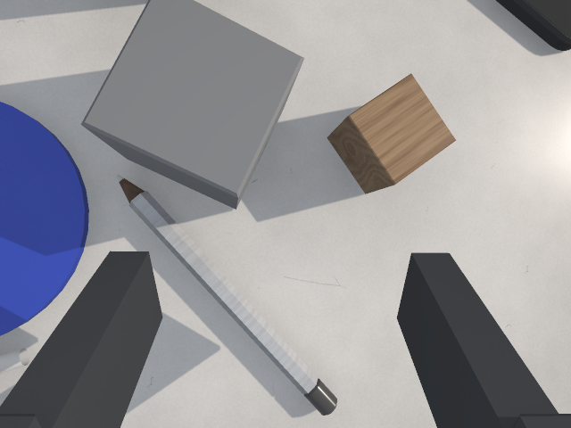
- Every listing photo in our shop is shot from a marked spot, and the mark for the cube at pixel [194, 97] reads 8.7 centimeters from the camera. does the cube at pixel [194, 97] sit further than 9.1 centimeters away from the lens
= No
